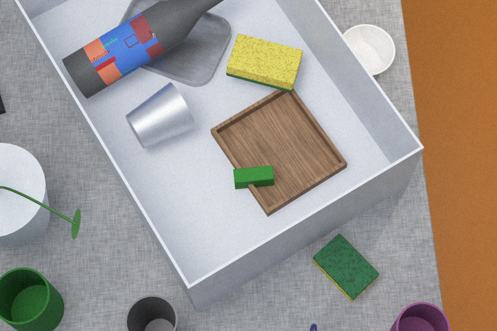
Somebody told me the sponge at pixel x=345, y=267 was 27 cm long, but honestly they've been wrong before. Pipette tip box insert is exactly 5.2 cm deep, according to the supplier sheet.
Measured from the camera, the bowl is 163 cm away.
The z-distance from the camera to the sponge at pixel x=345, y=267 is 147 cm.
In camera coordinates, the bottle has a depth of 152 cm.
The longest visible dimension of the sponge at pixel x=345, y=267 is 9 cm.
